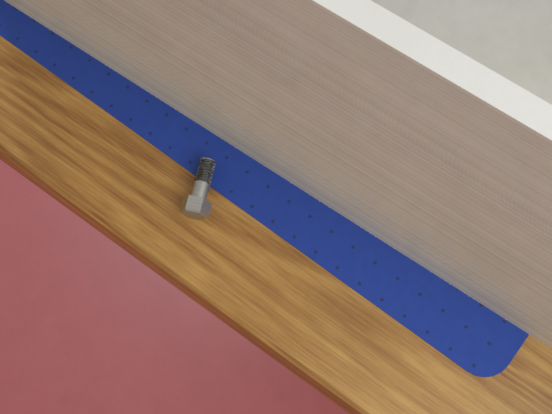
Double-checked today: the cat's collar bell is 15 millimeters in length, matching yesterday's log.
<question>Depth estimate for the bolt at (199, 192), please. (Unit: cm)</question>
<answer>43.7</answer>
